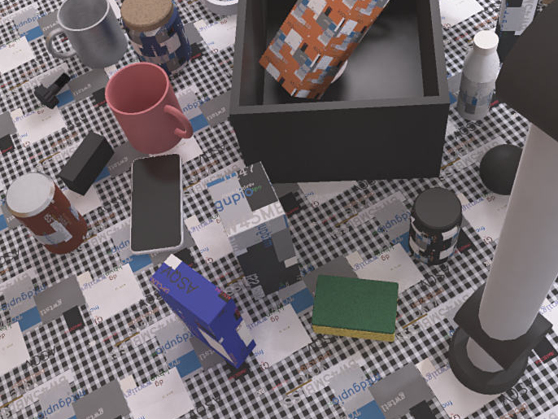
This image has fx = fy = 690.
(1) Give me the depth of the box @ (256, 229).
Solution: 29 inches.
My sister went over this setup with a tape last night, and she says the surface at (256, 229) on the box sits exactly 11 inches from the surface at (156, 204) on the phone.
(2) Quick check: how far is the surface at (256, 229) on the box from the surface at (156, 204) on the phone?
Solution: 11 inches, as you mentioned.
